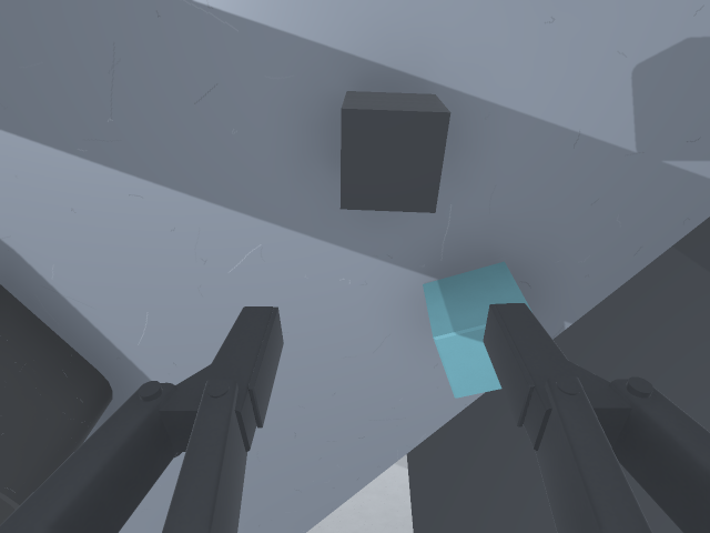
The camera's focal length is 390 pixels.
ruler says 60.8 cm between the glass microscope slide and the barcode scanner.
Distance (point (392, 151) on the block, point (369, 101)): 2.4 cm
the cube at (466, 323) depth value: 19.4 cm
